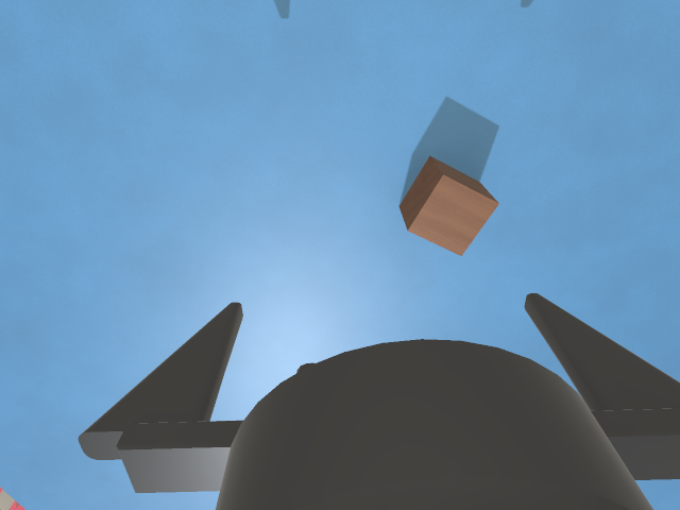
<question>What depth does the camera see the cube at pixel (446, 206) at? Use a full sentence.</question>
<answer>The camera depth at the cube at pixel (446, 206) is 6.9 inches.</answer>
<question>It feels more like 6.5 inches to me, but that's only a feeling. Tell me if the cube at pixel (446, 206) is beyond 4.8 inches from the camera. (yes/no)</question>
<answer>yes</answer>
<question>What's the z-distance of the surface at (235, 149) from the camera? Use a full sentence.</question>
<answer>The camera is separated from the surface at (235, 149) by 7.4 inches.</answer>
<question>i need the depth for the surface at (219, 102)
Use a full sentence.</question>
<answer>The distance between the lens and the surface at (219, 102) is 7.1 inches.</answer>
